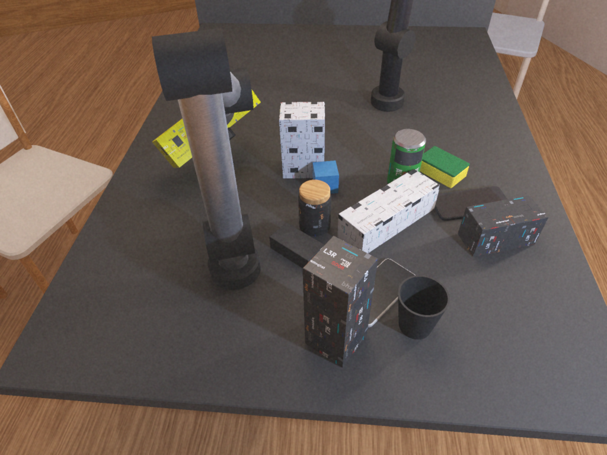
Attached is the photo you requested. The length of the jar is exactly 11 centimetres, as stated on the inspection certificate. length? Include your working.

Physical size = 11.0 cm (your figure)
There's nothing to calculate: the length is 11.0 cm.
